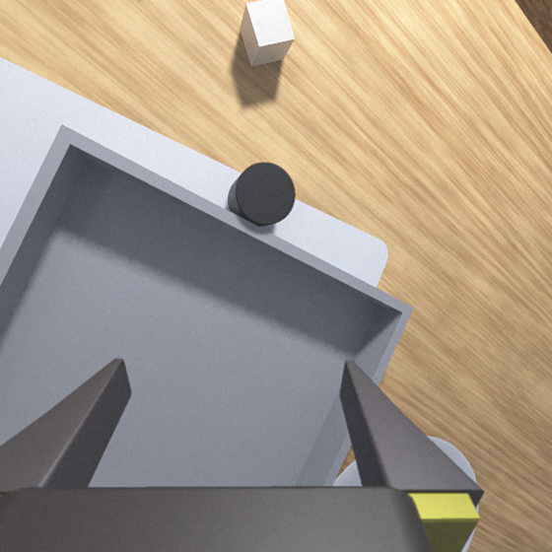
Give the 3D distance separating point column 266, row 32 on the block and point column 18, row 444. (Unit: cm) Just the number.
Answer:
24.6
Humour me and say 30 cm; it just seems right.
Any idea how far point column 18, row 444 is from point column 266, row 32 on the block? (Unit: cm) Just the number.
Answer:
24.6
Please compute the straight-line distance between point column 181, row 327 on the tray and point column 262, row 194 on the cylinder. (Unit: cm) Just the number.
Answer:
11.2
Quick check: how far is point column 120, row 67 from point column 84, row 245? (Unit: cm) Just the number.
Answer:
12
